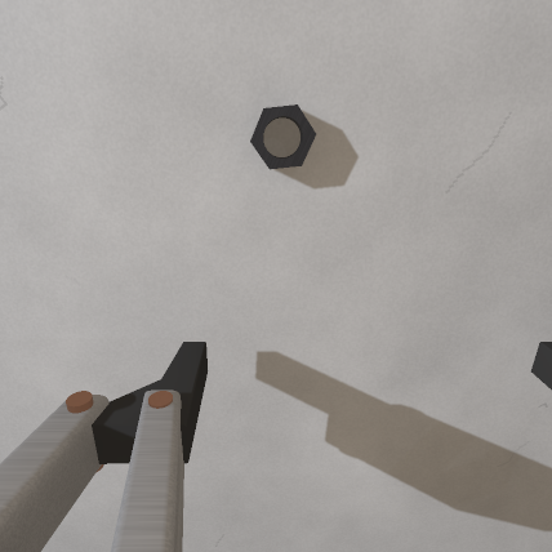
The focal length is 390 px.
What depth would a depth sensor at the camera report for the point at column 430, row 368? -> 11.5cm.
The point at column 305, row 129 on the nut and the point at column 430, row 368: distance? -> 7.7cm.
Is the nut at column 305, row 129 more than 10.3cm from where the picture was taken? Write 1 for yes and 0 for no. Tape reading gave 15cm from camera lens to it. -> 1
